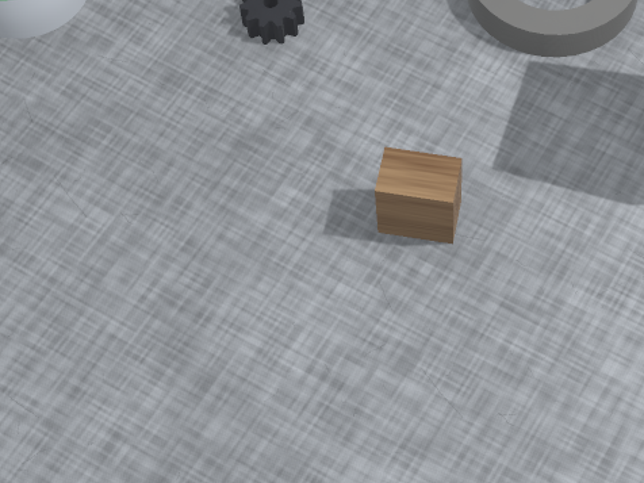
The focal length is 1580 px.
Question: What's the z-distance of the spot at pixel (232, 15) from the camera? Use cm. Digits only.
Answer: 104.7

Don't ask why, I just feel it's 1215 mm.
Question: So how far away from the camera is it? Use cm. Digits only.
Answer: 104.7

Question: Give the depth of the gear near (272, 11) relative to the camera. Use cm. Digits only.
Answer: 102.3

